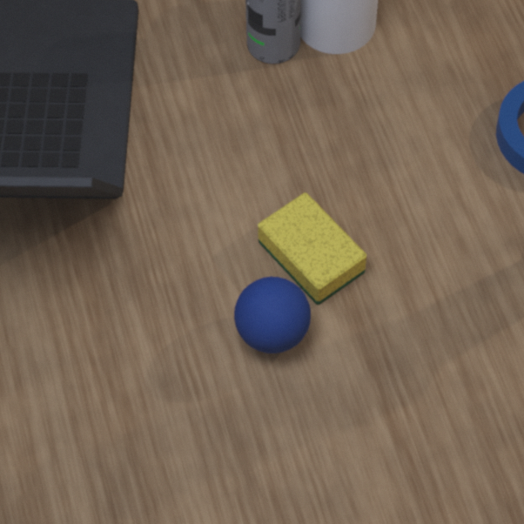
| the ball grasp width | 6 cm |
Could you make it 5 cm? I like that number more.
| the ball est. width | 6 cm |
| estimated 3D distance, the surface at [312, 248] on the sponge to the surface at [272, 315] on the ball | 10 cm |
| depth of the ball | 127 cm |
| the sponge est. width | 6 cm |
